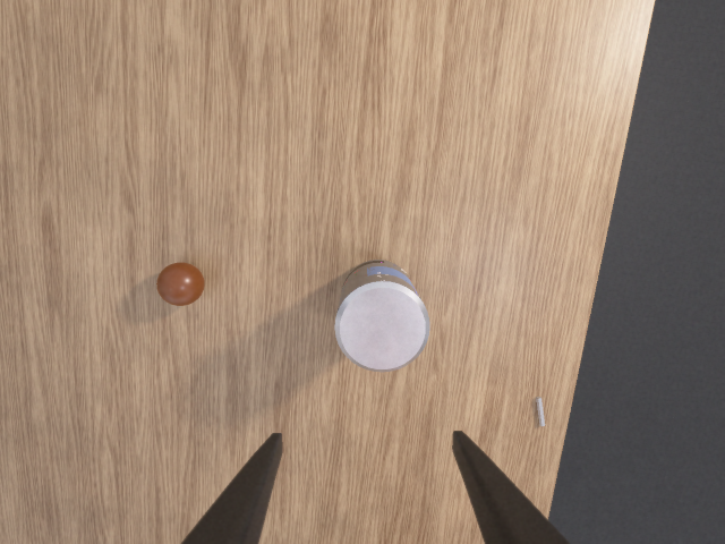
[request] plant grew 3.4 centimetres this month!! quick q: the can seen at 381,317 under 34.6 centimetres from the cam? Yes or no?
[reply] yes
